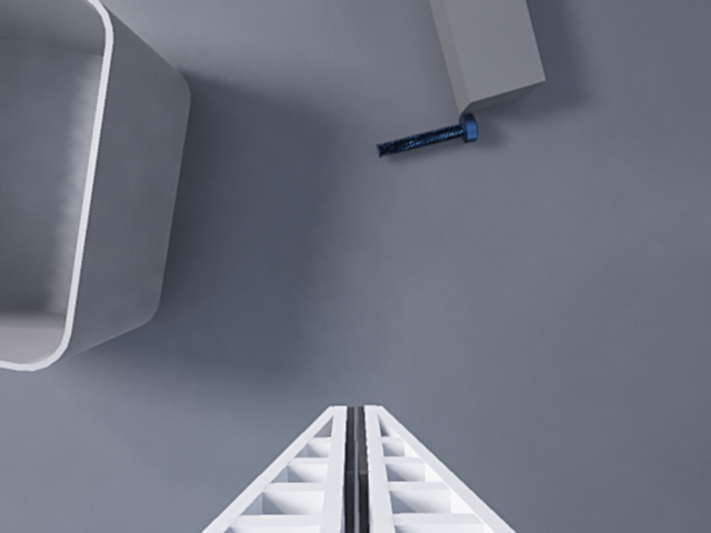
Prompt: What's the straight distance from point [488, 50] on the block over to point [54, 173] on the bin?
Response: about 23.6 centimetres

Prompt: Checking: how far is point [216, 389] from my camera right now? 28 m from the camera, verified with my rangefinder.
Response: It looks closer to 27.9 centimetres, so I'd double-check that 28 m.

